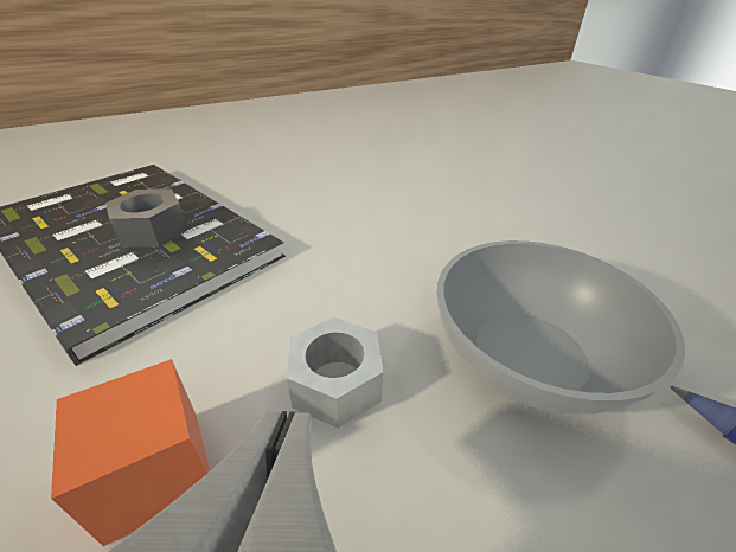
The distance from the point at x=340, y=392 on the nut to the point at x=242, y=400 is 0.049 m.
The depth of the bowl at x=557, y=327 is 0.203 m.
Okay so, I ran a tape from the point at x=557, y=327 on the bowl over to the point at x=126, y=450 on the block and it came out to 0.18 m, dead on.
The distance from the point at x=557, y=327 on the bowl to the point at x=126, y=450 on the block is 0.18 m.
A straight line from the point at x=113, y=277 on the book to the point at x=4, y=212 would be 0.122 m long.
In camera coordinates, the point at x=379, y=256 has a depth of 0.241 m.
